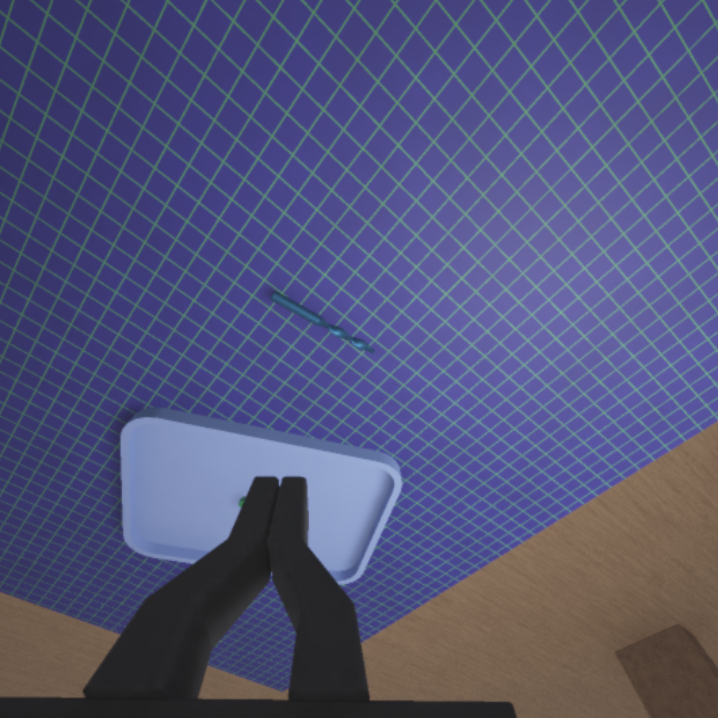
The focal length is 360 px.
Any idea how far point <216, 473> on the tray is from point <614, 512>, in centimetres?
187.1 cm.
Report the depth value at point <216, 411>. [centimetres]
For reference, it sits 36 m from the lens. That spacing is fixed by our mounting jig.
It looks closer to 35.5 cm, so I'd double-check that 36 m.
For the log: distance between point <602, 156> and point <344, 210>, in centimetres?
18.7 cm.
